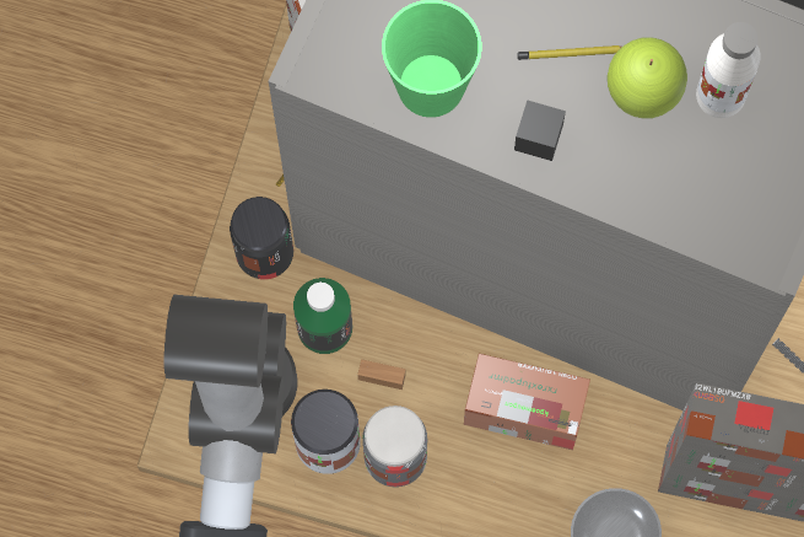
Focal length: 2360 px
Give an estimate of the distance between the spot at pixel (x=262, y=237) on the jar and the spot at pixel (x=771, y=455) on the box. 0.63 m.
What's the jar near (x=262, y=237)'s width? 0.06 m.
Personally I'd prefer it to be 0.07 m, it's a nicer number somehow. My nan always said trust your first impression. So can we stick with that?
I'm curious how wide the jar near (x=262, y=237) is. 0.06 m.
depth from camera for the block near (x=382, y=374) 2.69 m.
